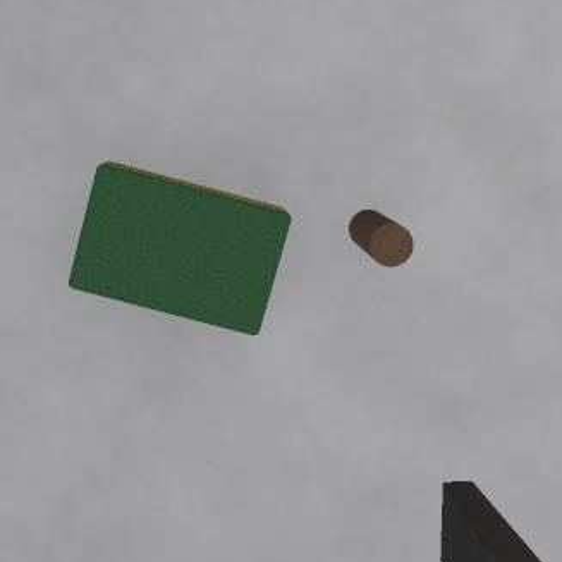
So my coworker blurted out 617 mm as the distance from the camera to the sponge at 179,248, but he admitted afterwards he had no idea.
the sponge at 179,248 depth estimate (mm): 379
